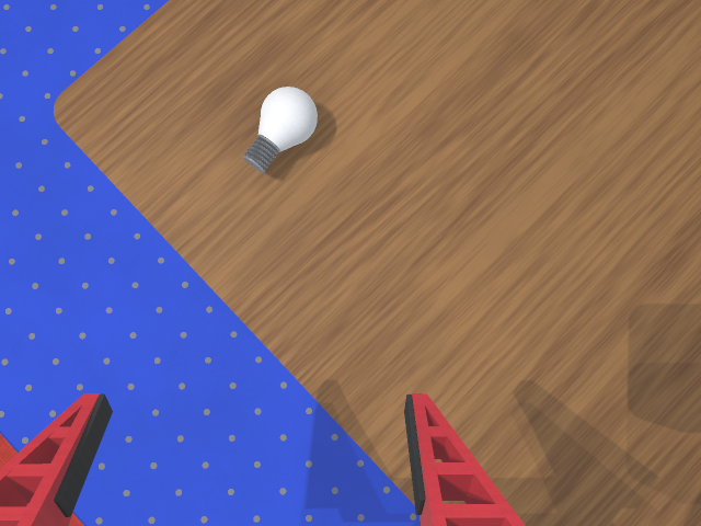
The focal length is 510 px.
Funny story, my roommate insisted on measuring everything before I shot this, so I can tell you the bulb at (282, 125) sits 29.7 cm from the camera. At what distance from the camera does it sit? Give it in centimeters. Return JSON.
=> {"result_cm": 29.7}
